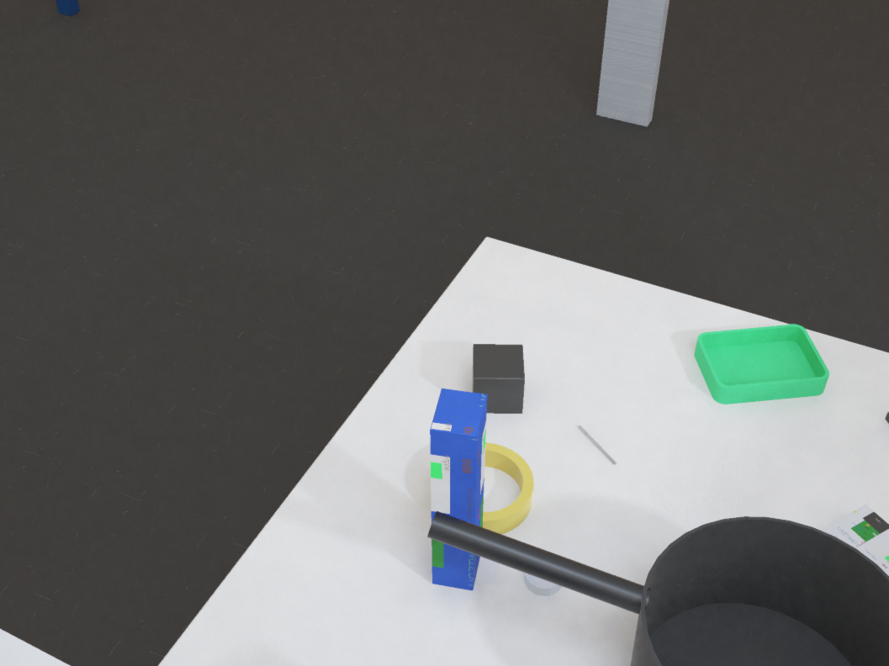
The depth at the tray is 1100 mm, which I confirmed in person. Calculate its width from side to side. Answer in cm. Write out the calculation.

Distance = 110.0 cm, as given
Endpoints: (699, 369), (822, 358)
Size in pixels = √((822 − 699)² + (369 − 358)²) = 123 px
Focal length ≈ 1100 px
True size = distance × size in pixels / focal length = 110.0 × 123 / 1100 = 12.3 cm
